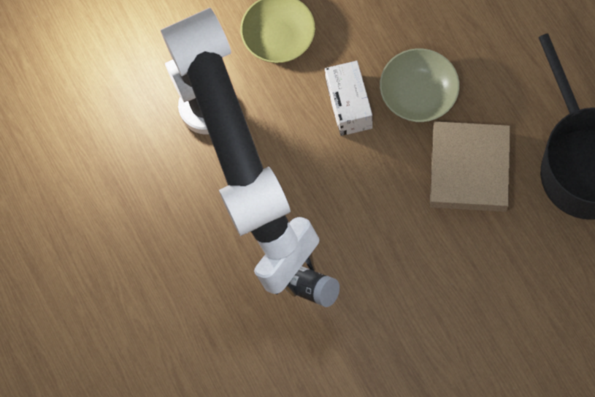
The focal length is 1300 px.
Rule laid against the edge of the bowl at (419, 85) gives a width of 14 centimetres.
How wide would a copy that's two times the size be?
28 centimetres.
